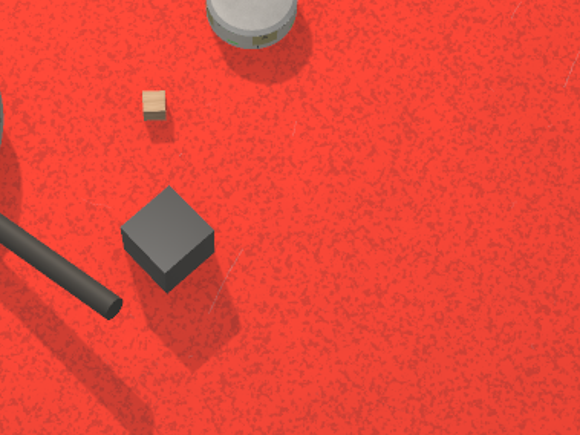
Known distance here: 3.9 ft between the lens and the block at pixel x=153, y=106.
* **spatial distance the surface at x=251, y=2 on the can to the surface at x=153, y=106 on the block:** 0.3 ft.
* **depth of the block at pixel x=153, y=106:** 3.9 ft.
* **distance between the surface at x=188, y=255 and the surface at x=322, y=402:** 0.4 ft.
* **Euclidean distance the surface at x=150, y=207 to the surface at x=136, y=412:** 0.4 ft.
